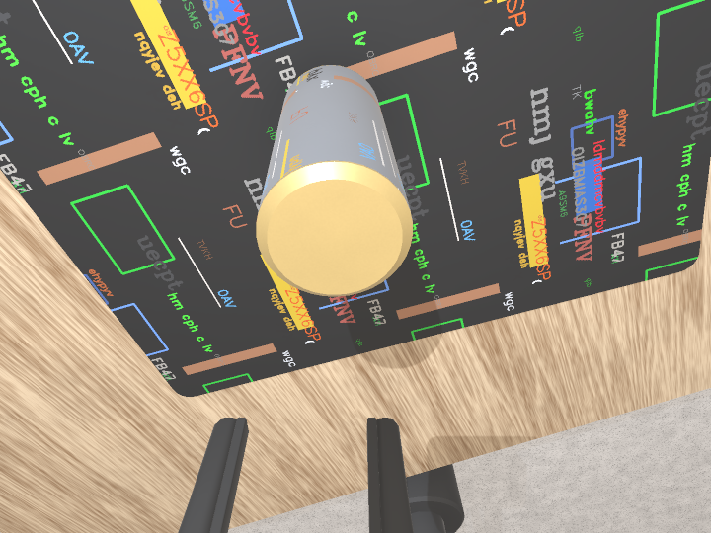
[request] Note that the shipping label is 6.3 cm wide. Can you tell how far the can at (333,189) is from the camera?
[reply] The depth is 15.3 cm.
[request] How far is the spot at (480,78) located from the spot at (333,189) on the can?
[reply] 15.7 cm or so.
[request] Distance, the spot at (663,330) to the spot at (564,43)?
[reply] Roughly 24.5 cm.
